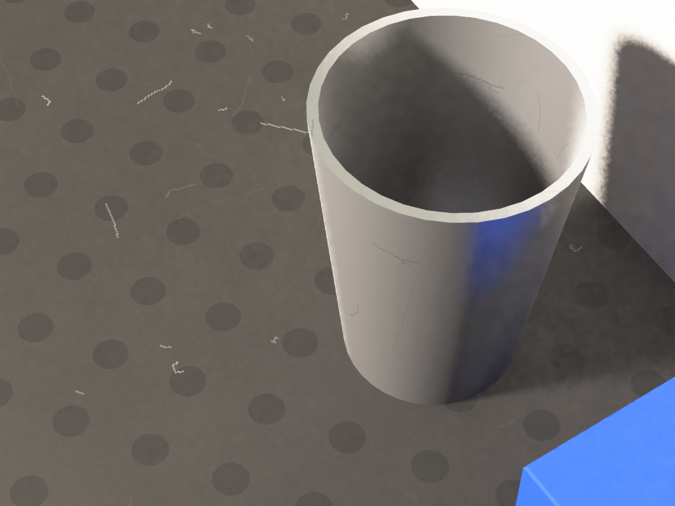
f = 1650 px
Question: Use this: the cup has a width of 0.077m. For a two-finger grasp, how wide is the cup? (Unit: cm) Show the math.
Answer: Actual span = 7.7 cm, as given
There's nothing to calculate: the width is 7.7 cm.
